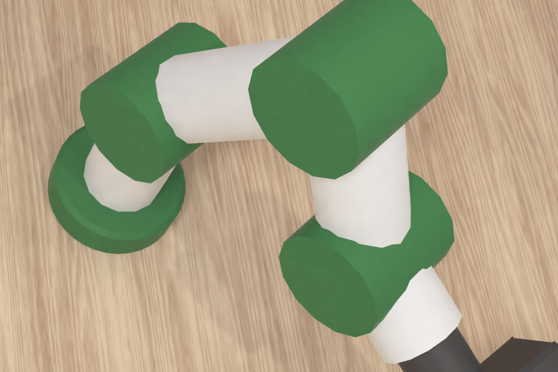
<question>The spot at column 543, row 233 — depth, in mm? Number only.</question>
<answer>1111</answer>
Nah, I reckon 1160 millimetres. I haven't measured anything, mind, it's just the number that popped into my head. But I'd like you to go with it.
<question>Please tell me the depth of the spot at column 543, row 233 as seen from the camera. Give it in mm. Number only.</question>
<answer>1111</answer>
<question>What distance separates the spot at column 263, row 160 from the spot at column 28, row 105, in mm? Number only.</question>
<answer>200</answer>
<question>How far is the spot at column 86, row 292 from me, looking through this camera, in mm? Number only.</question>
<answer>931</answer>
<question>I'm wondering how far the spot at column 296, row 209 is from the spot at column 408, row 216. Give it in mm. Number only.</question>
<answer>274</answer>
